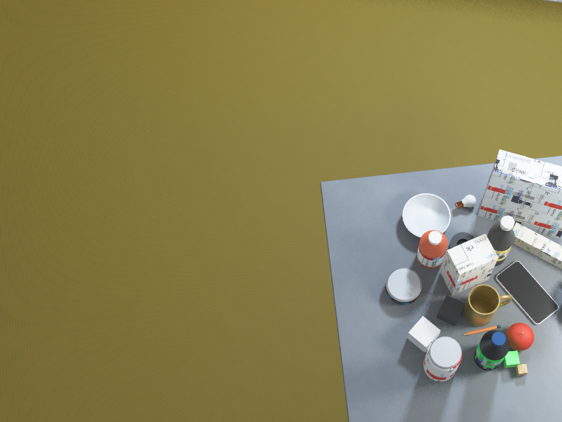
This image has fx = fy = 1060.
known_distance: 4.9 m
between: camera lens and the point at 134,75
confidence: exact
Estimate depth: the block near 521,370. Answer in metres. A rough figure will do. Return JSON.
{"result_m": 3.2}
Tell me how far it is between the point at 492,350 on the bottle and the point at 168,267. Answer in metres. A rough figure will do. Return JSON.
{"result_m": 1.8}
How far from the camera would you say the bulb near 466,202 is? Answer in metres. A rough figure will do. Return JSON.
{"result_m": 3.4}
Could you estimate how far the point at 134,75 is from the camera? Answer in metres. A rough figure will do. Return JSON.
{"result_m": 4.9}
